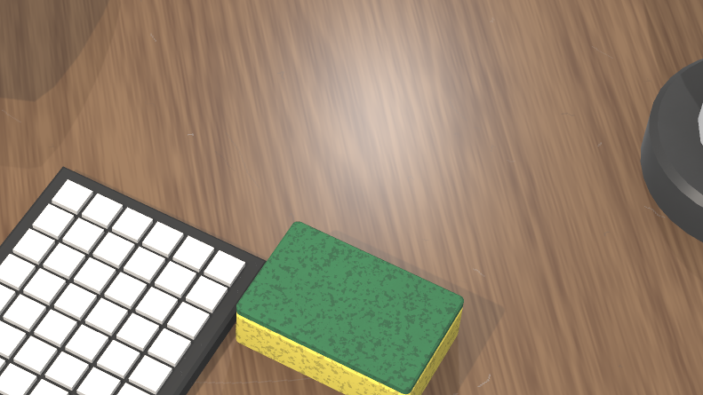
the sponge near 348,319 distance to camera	98.6 centimeters
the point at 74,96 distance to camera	110.9 centimeters
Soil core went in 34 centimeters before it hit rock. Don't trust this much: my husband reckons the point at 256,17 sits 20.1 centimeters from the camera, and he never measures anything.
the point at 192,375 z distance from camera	98.7 centimeters
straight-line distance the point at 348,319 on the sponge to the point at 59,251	16.1 centimeters
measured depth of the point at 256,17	115.2 centimeters
